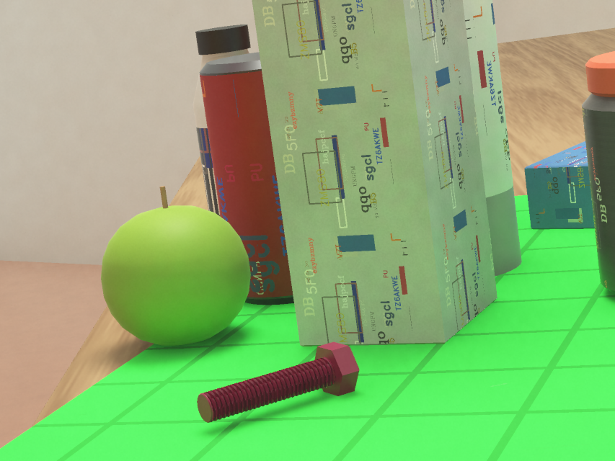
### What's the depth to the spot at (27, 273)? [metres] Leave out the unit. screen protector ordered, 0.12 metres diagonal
4.56

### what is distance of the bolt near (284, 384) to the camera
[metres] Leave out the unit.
0.63

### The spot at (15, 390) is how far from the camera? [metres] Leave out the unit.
3.31

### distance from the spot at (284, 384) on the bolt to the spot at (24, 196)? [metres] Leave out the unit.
4.14

